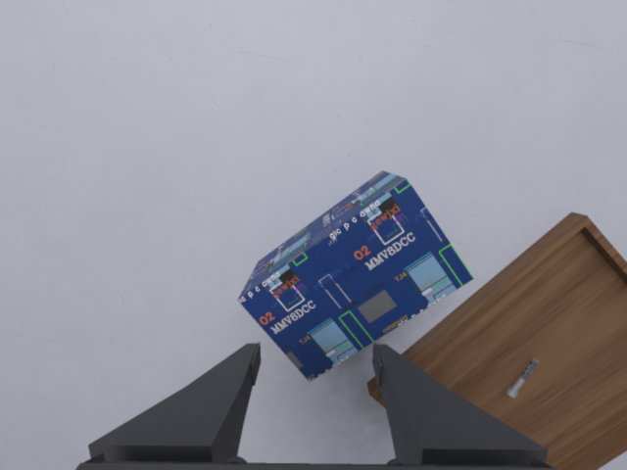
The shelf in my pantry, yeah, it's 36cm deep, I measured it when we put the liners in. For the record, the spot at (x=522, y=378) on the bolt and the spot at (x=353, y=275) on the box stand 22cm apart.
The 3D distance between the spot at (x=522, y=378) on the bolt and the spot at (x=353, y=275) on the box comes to 22cm.
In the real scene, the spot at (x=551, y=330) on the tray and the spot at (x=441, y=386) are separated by 26.1cm, point to point.
